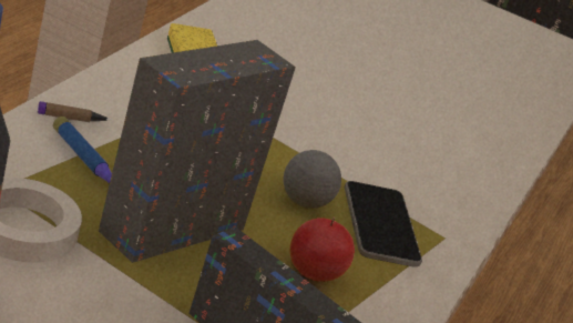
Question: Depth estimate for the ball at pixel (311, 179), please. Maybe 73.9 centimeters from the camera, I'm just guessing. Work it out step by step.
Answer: Physical span ~ 6.4 cm
Edge pixels: (284, 179), (340, 179)
Span in the image = 340 - 284 = 56 px
Focal length ~ 1210 px
Distance from the camera = focal length * physical span / span in the image = 1210 * 6.4 / 56 = 138.3 cm
